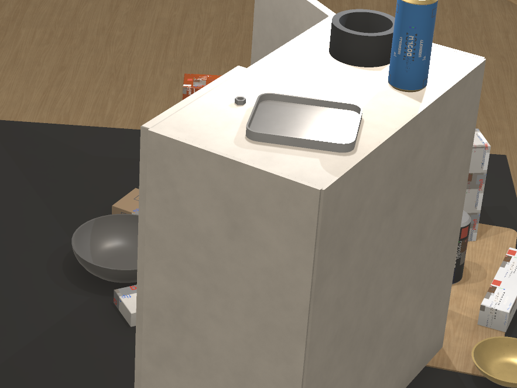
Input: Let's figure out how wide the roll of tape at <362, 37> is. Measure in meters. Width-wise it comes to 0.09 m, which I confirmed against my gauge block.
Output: 0.09 m
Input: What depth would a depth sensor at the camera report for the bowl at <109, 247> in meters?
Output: 2.6 m.
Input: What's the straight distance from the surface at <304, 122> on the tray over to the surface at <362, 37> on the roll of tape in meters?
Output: Straight line: 0.22 m.
